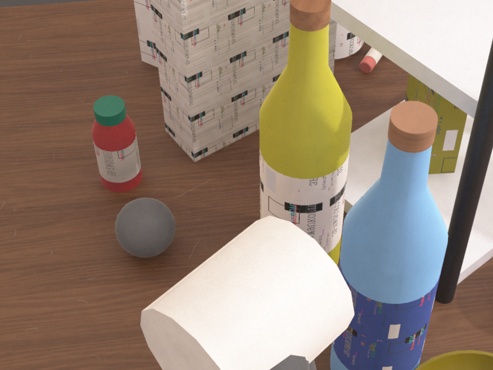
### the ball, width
approx. 0.055 metres

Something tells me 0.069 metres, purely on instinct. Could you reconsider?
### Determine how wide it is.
approx. 0.055 metres

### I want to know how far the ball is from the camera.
approx. 0.823 metres

